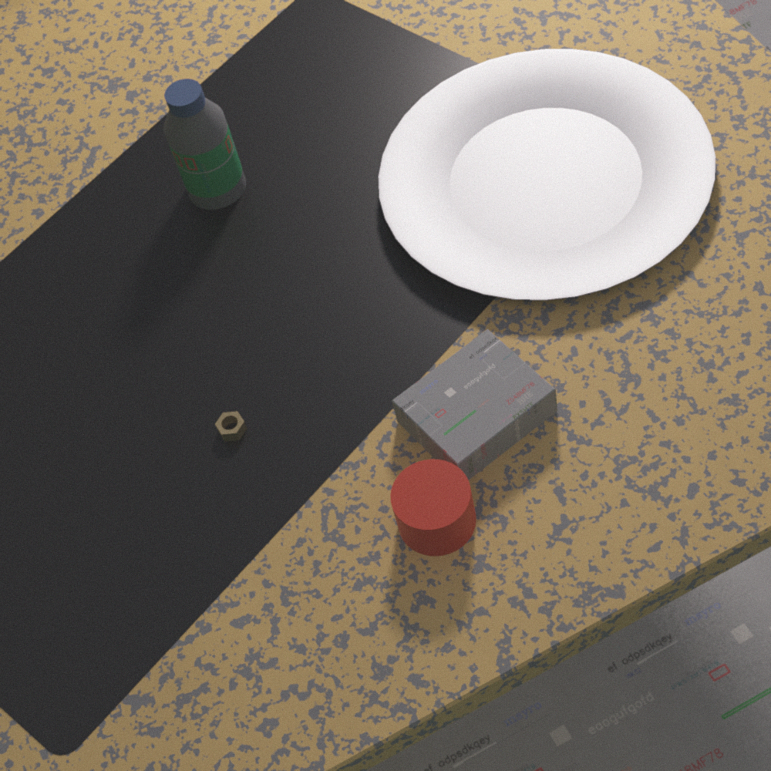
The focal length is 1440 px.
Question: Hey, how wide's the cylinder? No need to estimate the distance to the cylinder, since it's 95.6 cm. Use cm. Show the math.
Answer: Distance = 95.6 cm, as given
Edge pixels: (396, 517), (472, 498)
Size in pixels = √((472 − 396)² + (517 − 498)²) = 78 px
Physical size = distance × size in pixels ÷ focal length = 95.6 × 78 ÷ 1440 = 5.2 cm
